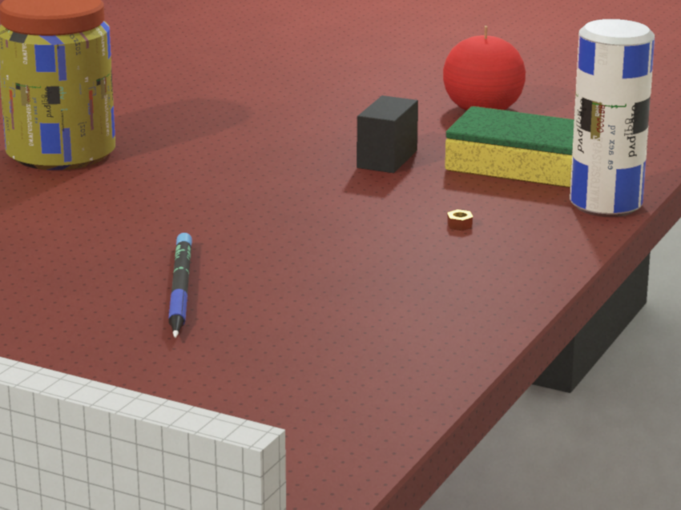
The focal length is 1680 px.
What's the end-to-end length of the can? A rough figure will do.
14 centimeters

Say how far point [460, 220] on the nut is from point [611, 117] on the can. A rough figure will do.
13 centimeters

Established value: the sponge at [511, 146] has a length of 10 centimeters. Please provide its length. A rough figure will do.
10 centimeters

